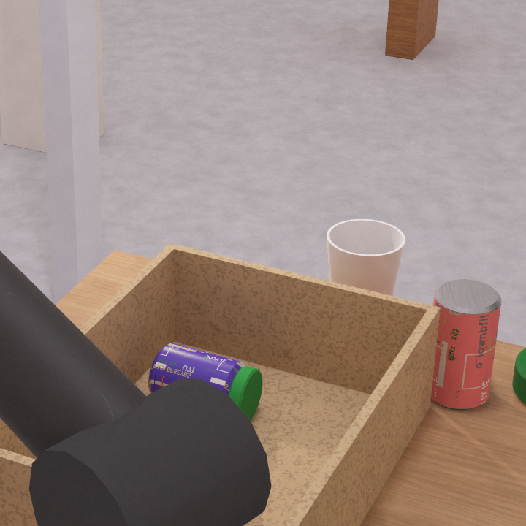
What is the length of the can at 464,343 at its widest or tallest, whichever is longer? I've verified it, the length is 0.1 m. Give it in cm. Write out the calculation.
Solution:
Real size ≈ 10.0 cm, as given
There's nothing to calculate: the length is 10.0 cm.
